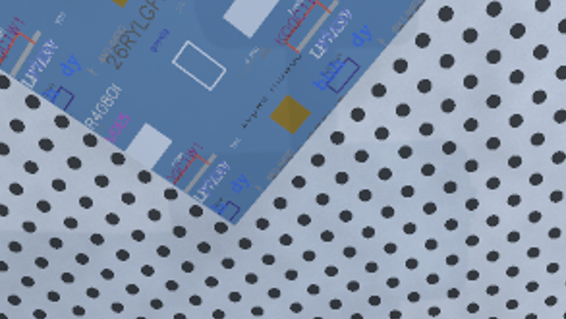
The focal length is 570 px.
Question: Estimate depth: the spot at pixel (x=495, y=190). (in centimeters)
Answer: 24.8 cm

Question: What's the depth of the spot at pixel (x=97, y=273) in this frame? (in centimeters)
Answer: 28.2 cm

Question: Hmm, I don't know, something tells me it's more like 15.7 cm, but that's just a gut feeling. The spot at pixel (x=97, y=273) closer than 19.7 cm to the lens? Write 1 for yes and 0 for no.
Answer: 0

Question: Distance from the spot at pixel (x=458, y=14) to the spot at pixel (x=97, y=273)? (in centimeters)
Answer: 20.3 cm

